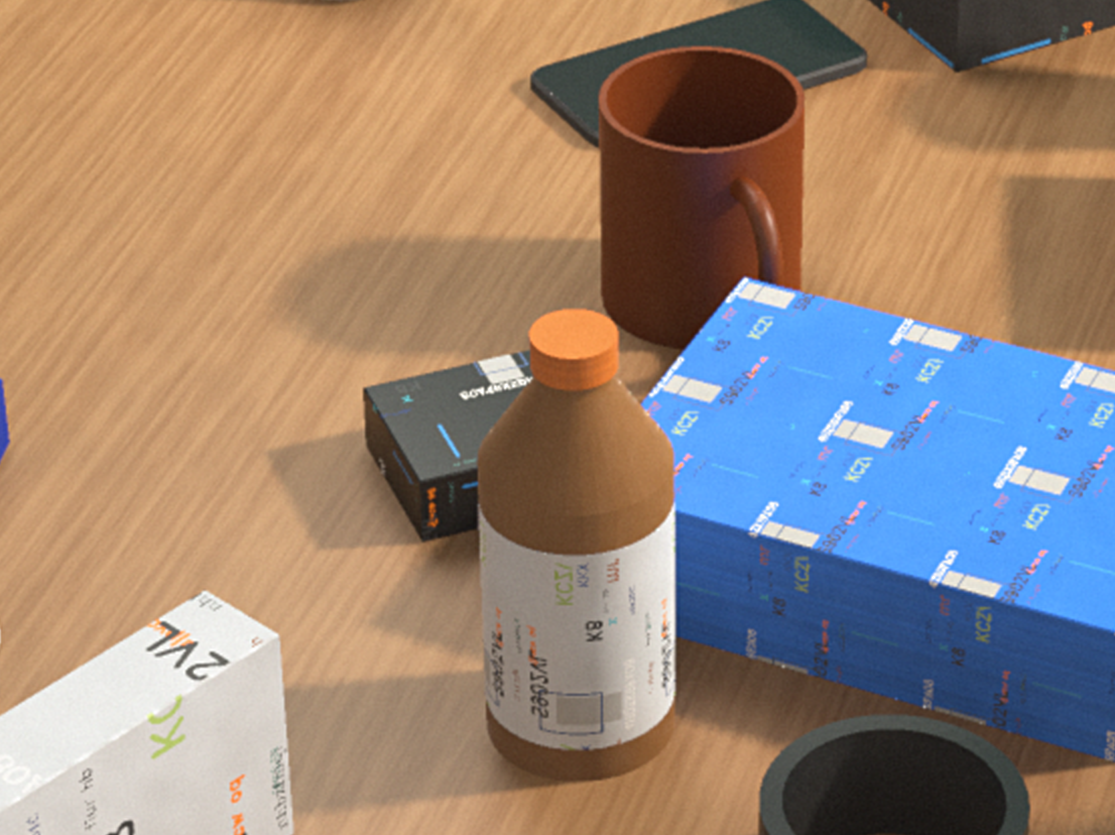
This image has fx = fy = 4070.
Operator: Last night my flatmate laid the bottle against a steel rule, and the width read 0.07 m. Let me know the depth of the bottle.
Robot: ~1.47 m
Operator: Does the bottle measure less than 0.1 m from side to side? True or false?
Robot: True
